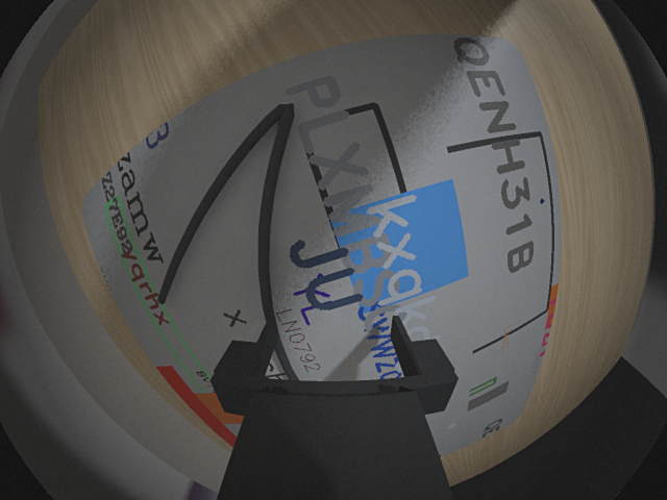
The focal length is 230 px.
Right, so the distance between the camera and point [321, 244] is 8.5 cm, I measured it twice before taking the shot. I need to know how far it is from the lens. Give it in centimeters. 8.5 cm
